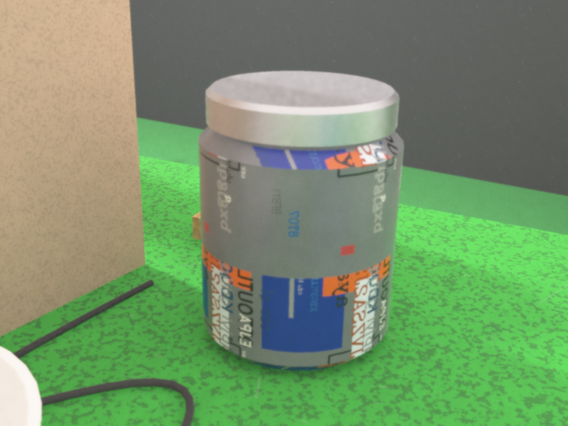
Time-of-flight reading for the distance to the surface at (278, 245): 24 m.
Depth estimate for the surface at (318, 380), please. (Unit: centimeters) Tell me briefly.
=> Close to 26.1cm.
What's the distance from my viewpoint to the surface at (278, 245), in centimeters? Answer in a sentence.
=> 24 m can't be right. It looks like about 24.1cm.
